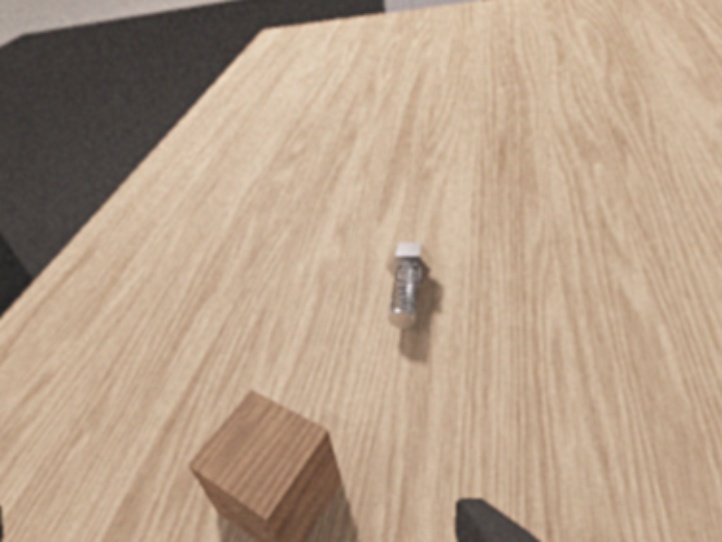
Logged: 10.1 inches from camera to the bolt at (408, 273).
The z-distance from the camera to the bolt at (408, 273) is 10.1 inches.
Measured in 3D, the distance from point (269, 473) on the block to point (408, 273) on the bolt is 4.8 inches.
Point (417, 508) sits 7.5 inches from the camera.
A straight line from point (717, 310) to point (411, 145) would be 8 inches long.
